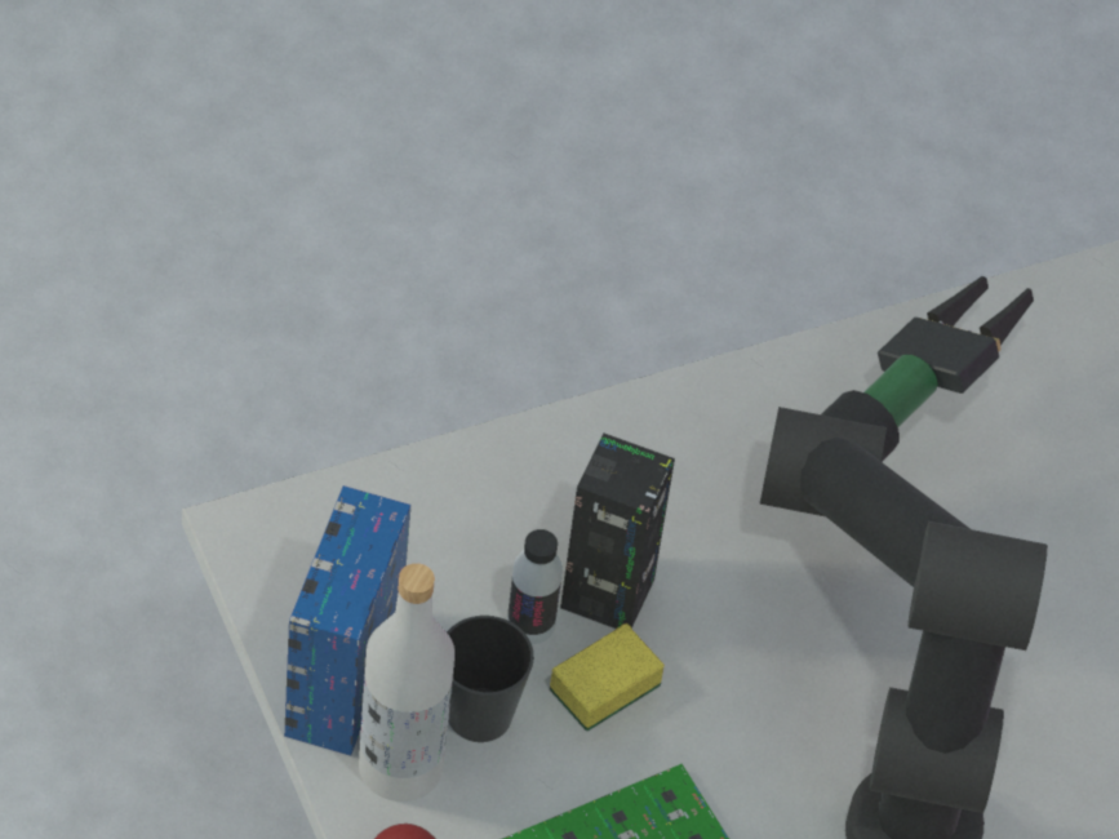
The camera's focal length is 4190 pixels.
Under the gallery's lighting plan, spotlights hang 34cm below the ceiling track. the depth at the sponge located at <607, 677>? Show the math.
Physical size ≈ 6.5 cm
Endpoints: (588, 647), (625, 707)
Size in the image = √((625 - 588)² + (707 - 647)²) = 70 px
Depth = focal length × physical size / size in the image = 4190 × 6.5 / 70 = 389.1 cm
